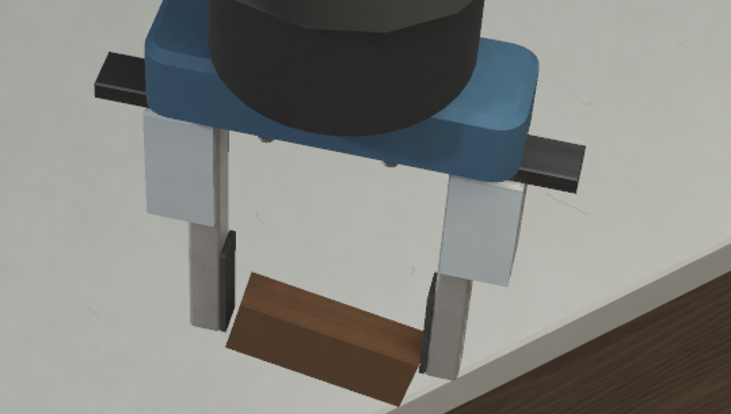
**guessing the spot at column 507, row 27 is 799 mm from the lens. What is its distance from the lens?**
977 mm

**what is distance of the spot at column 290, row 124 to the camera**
508 mm

